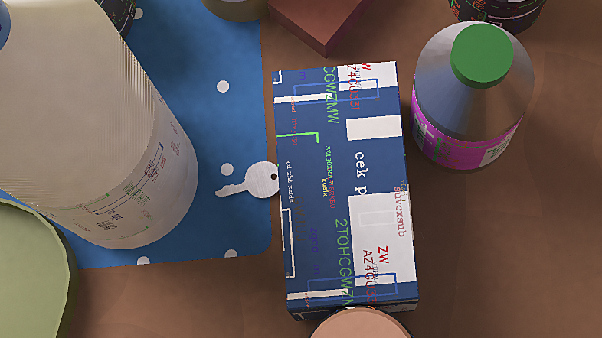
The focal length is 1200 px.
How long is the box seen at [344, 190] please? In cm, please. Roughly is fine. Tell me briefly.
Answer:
Around 13 cm long.
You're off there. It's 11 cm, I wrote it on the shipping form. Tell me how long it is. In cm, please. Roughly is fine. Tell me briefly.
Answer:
According to the information above, 11 cm.
